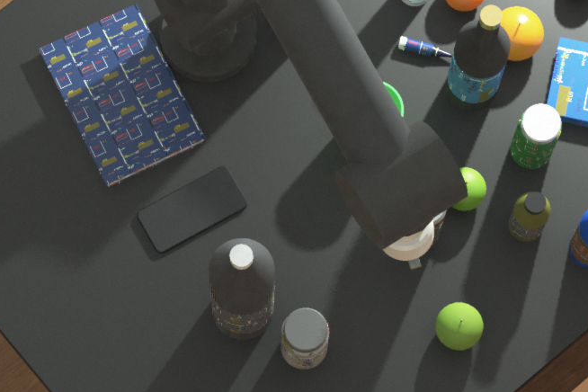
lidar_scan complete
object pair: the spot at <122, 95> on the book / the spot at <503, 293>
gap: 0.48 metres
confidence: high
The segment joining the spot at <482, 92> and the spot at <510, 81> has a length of 0.09 metres.
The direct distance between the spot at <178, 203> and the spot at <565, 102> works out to 0.45 metres.
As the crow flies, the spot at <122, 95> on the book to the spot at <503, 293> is 0.48 metres.
